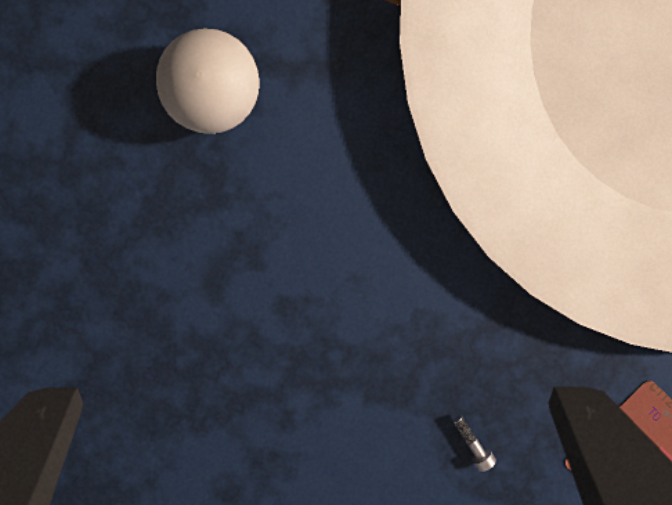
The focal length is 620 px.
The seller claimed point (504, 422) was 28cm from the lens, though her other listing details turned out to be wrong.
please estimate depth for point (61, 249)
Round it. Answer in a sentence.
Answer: The depth of point (61, 249) is 27cm.
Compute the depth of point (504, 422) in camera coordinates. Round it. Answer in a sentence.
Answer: The distance from the camera to point (504, 422) is 29cm.
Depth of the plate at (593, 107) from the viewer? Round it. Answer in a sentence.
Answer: The plate at (593, 107) is at a depth of 26cm.
